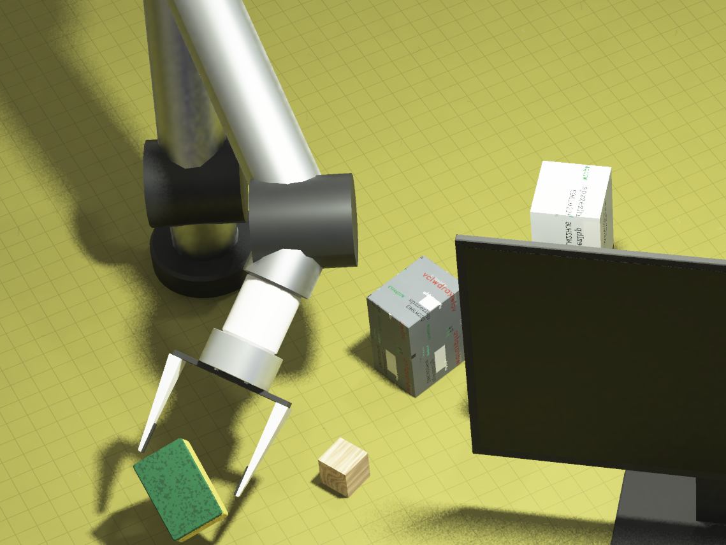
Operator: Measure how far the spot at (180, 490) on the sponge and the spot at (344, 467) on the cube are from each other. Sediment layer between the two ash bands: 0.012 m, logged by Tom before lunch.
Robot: The direct distance between the spot at (180, 490) on the sponge and the spot at (344, 467) on the cube works out to 0.18 m.
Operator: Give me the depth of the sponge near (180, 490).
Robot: The camera is separated from the sponge near (180, 490) by 3.3 m.
